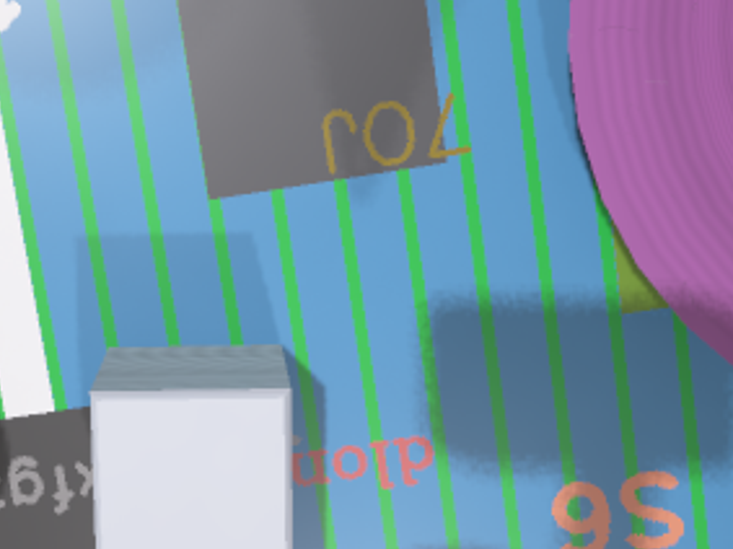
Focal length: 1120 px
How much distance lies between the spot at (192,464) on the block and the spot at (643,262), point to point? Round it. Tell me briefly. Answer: ~4 inches
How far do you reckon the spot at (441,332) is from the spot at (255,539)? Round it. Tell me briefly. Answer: About 2 inches.
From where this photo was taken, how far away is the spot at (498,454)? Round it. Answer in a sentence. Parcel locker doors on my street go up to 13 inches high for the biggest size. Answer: The spot at (498,454) sits about 9 inches away.
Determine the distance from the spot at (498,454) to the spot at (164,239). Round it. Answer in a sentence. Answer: I get 3 inches.
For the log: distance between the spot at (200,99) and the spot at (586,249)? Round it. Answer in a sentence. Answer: My estimate is 3 inches.
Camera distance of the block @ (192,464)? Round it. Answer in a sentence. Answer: I'd say 8 inches.
